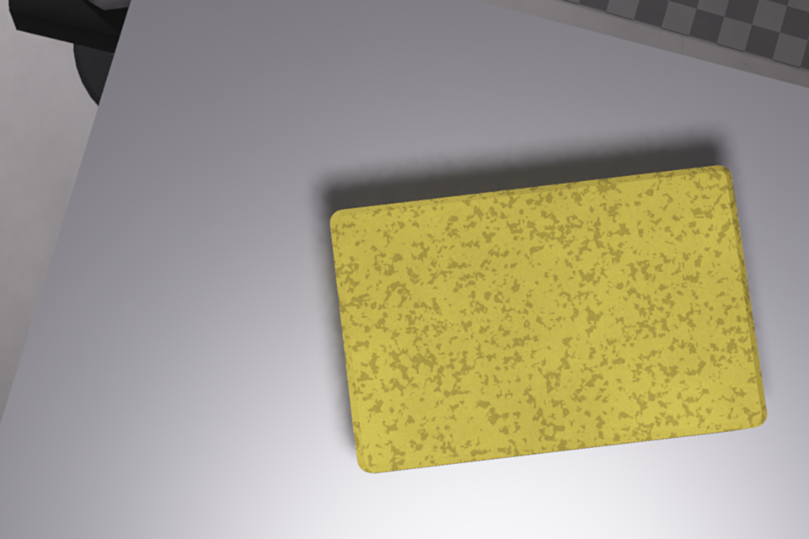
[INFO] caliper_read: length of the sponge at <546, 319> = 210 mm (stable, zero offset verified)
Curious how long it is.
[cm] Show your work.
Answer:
Actual span = 21.0 cm (given)
So the length is 21.0 cm.
